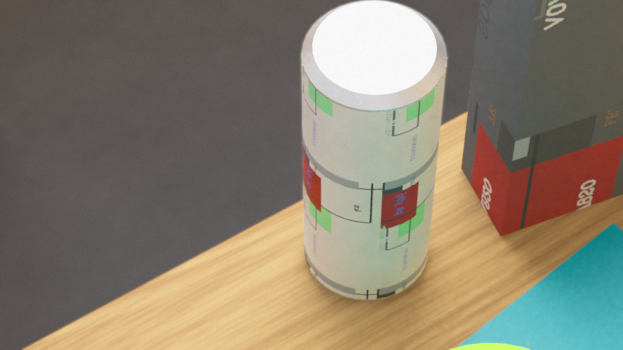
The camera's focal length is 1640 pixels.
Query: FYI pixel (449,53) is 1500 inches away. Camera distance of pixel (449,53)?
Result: I think there's been a mix-up: it looks like 78 inches, not 1500 inches.
